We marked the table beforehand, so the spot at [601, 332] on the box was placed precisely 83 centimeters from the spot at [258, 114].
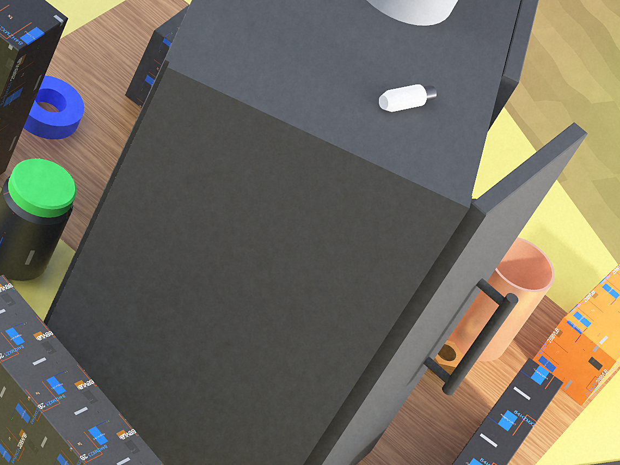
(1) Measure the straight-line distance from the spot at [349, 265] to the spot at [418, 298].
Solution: I get 8 centimeters.
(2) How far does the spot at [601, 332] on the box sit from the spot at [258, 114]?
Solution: 83 centimeters
